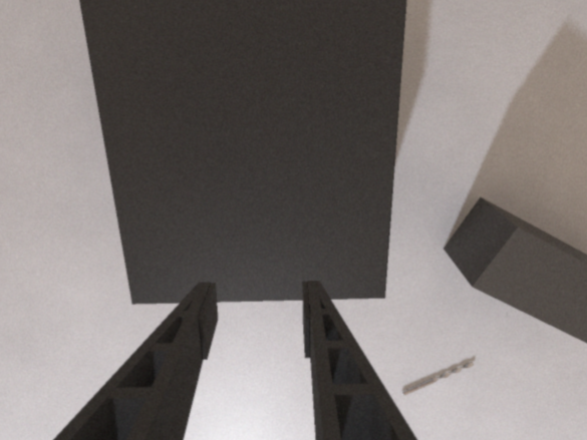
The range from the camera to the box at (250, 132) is 193 millimeters.
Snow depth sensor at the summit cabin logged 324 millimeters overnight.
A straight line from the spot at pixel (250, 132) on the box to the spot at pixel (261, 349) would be 167 millimeters long.
